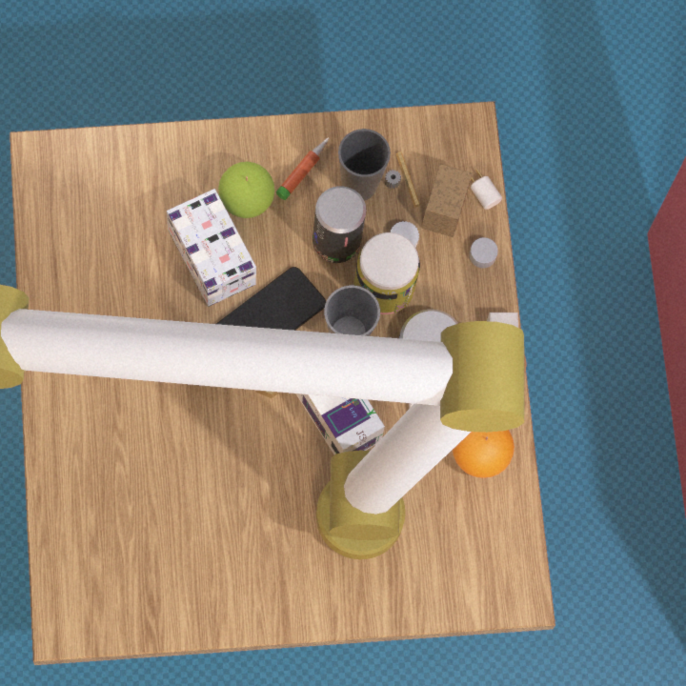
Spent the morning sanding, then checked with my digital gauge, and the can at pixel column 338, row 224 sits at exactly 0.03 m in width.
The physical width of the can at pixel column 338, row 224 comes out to 0.03 m.
